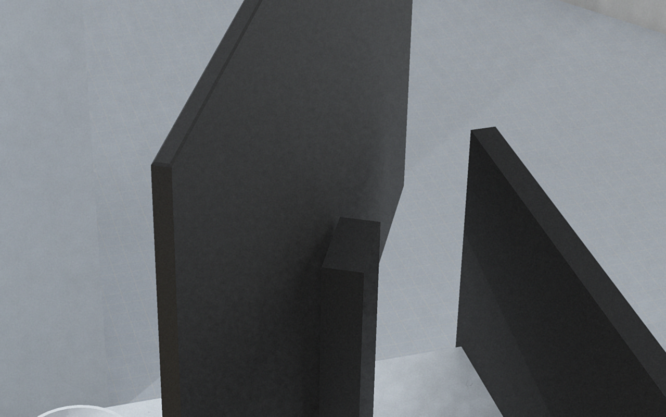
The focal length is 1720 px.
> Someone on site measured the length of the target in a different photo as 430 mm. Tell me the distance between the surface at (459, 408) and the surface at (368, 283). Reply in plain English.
The 3D distance between the surface at (459, 408) and the surface at (368, 283) comes to 341 mm.
